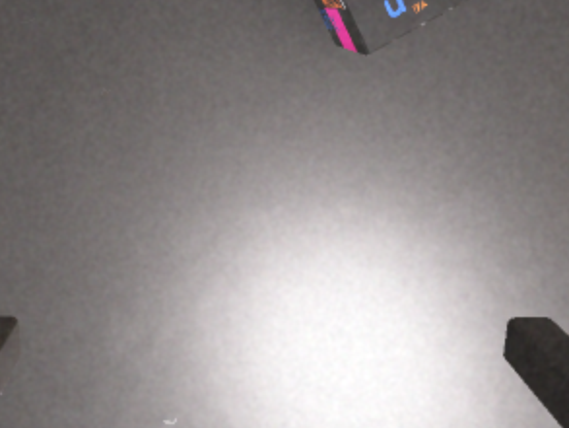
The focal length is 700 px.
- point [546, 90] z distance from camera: 0.273m
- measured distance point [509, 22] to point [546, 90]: 0.03m
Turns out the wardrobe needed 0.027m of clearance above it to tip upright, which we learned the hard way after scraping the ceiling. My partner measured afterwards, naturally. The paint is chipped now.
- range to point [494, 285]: 0.295m
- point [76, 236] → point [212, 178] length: 0.056m
